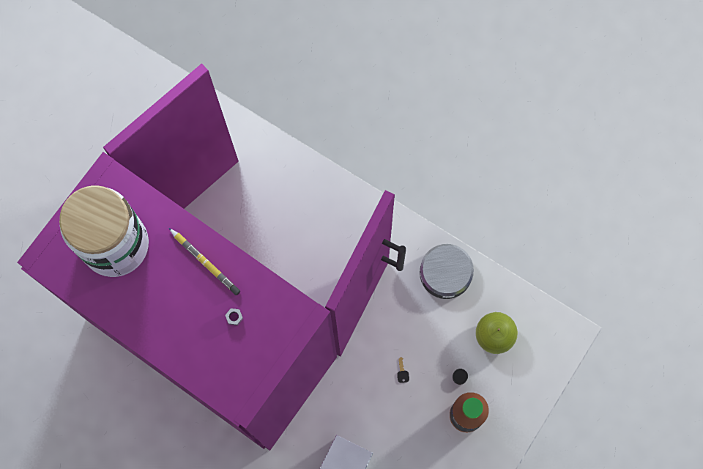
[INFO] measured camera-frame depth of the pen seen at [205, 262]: 1.75 m
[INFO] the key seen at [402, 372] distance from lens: 2.17 m
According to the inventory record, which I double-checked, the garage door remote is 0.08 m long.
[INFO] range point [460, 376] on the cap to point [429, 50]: 1.27 m
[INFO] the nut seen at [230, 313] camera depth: 1.73 m
